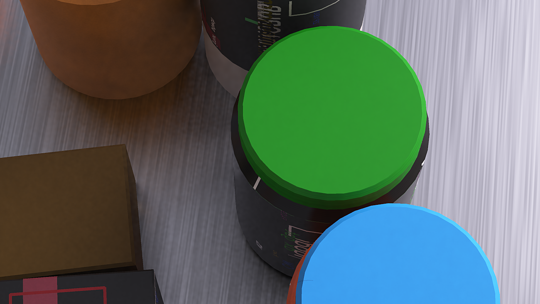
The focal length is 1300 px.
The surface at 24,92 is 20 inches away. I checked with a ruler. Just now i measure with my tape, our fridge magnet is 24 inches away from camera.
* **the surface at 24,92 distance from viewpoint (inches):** 20
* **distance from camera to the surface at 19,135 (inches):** 20
